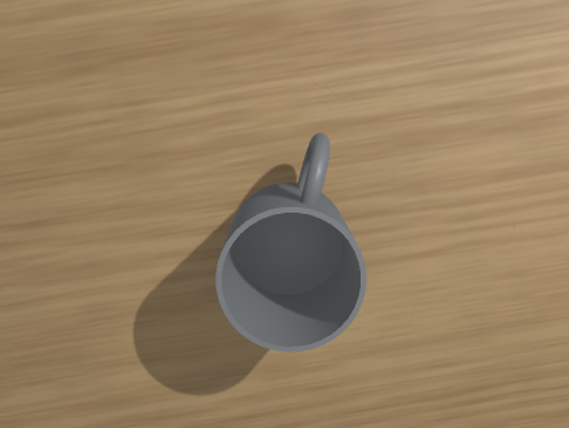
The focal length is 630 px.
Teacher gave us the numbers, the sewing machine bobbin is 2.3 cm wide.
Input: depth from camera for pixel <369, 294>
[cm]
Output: approx. 43.2 centimeters
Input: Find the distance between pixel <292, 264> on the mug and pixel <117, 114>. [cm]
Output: approx. 14.8 centimeters
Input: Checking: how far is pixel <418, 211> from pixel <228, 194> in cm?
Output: approx. 12.7 centimeters
